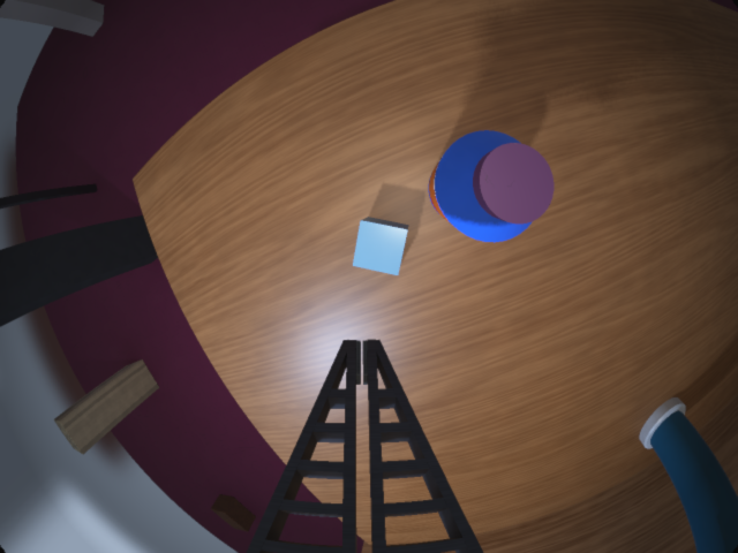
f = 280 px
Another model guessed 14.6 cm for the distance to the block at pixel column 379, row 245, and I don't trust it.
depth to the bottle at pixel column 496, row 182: 9 cm
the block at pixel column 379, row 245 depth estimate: 19.6 cm
